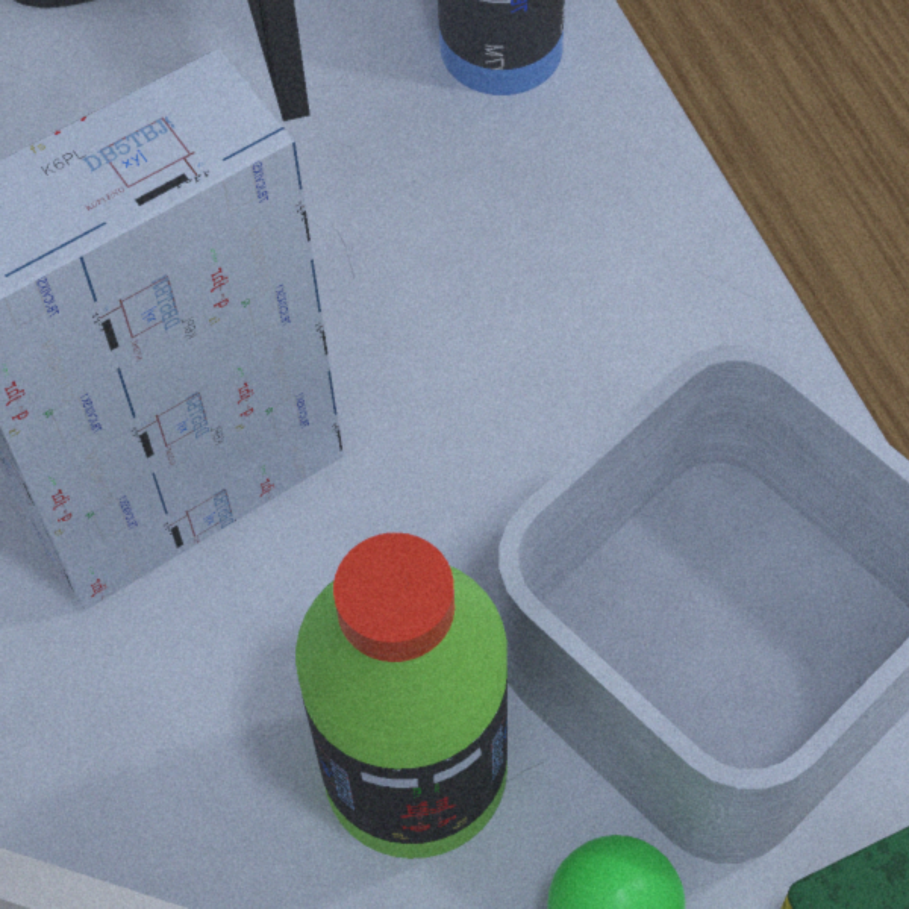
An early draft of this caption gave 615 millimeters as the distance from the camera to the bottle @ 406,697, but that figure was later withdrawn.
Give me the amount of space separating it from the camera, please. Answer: 525 millimeters
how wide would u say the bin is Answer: 127 millimeters
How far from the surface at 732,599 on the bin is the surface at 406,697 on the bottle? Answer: 164 millimeters
